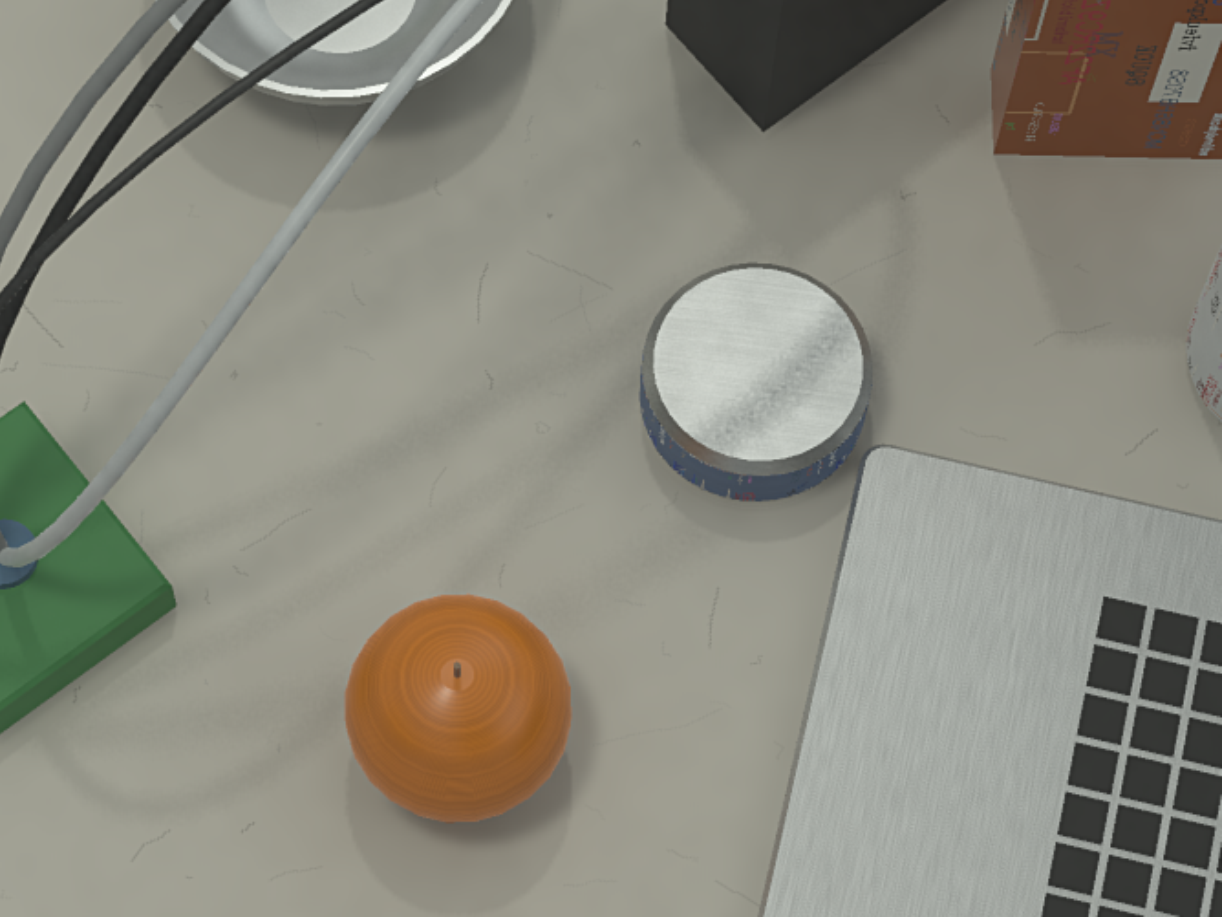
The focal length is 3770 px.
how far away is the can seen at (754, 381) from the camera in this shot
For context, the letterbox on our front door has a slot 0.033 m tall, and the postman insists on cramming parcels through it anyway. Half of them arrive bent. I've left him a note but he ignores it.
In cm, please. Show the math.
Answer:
Physical size ≈ 8.4 cm
Opposite edges: (641, 382), (871, 382)
Apparent size = 871 - 641 = 230 px
Depth = focal length · physical size / apparent size = 3770 · 8.4 / 230 = 137.7 cm
